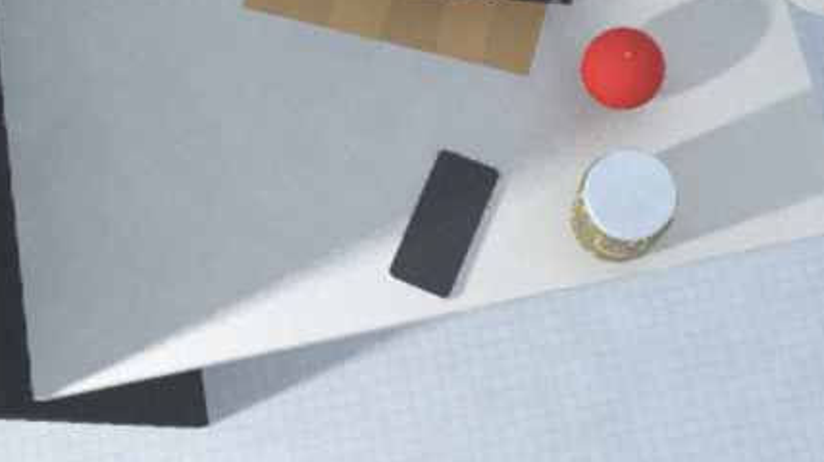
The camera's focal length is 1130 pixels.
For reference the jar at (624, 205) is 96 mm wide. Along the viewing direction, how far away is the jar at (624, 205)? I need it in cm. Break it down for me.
True span ≈ 9.6 cm, as given
Endpoints: (580, 183), (666, 226)
Apparent span = √((666 - 580)² + (226 - 183)²) = 96 px
Depth = focal length · true span / apparent span = 1130 · 9.6 / 96 = 113.0 cm
